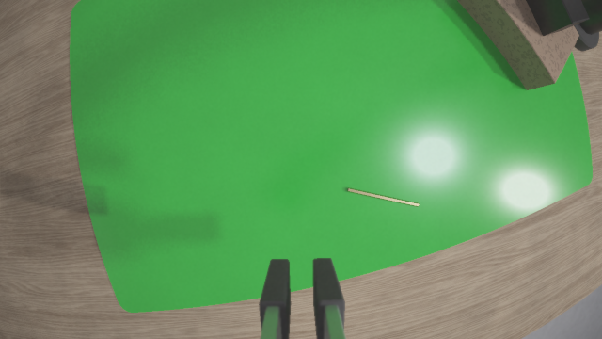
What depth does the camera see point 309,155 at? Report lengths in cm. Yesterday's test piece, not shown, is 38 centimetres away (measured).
Maybe 23.3cm.

